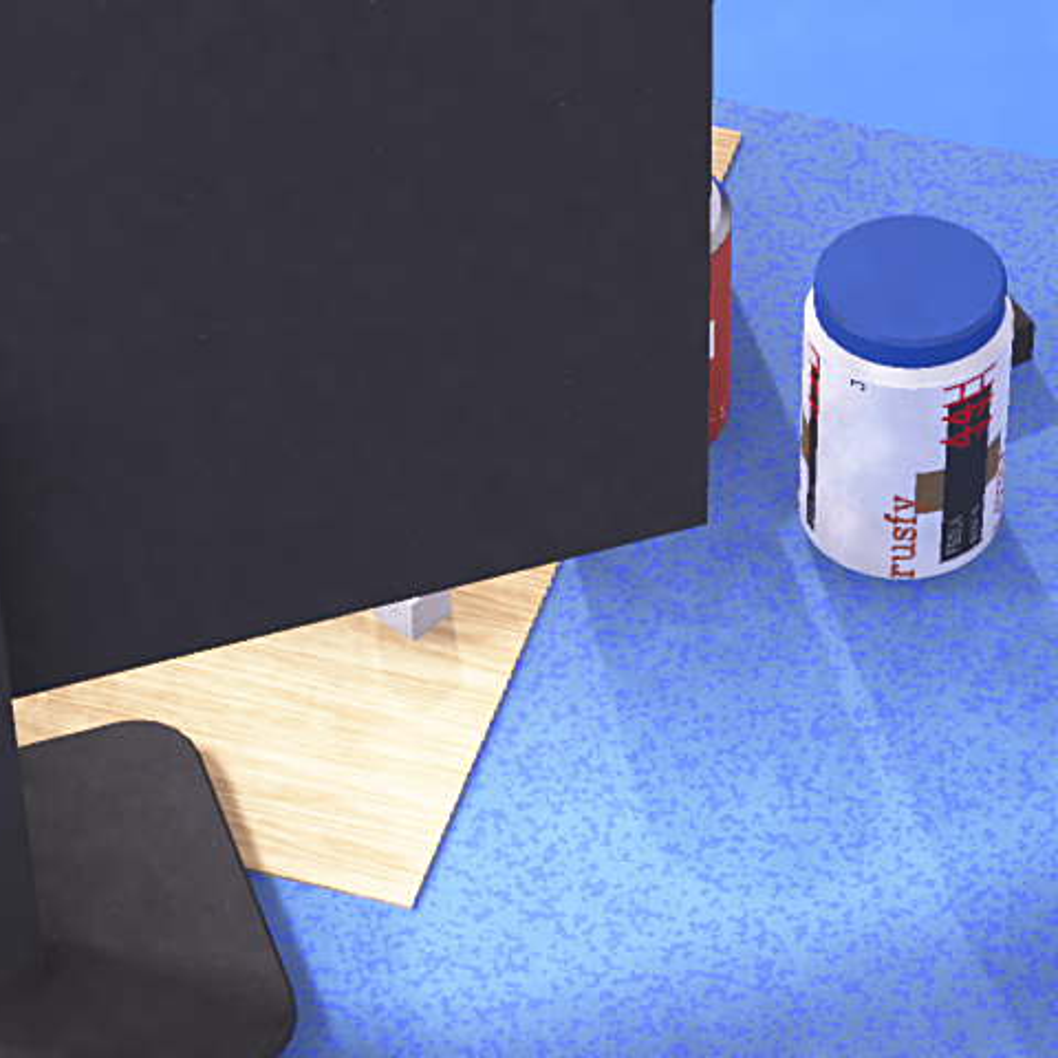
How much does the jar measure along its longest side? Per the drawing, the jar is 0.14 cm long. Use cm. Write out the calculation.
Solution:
0.14 cm can't be right, so I'll go by the picture.
Distance from the camera ≈ 201.8 cm
Endpoints: (896, 578), (913, 217)
Apparent size = √((913 - 896)² + (578 - 217)²) = 361 px
Focal length ≈ 5410 px
True size = distance from the camera · apparent size / focal length = 201.8 · 361 / 5410 = 13.5 cm
